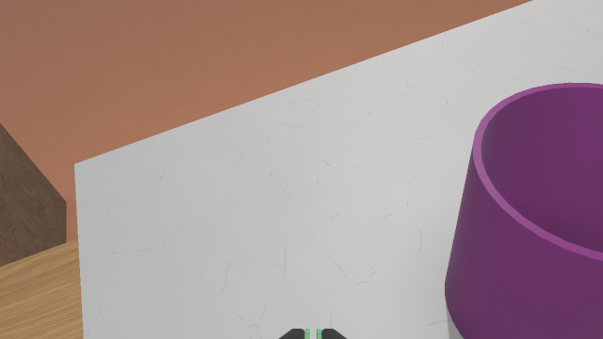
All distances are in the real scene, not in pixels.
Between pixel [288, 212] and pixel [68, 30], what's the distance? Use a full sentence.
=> The direct distance between pixel [288, 212] and pixel [68, 30] works out to 107.5 in.
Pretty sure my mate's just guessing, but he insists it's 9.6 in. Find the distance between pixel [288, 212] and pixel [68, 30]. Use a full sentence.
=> A string stretched from pixel [288, 212] to pixel [68, 30] would measure 107.5 in.
